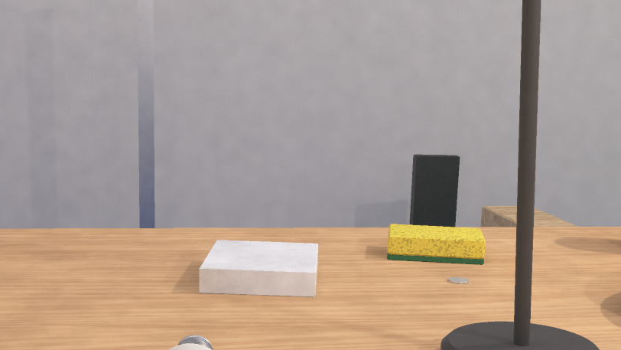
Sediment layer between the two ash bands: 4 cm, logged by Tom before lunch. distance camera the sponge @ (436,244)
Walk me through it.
Actual size: about 10.5 cm
Opposite edges: (387, 241), (484, 246)
Apparent size = sqrt((484 - 387)^2 + (246 - 241)^2) = 97 px
Focal length: about 920 px
Distance from the camera = focal length * actual size / apparent size = 920 * 10.5 / 97 = 99.6 cm
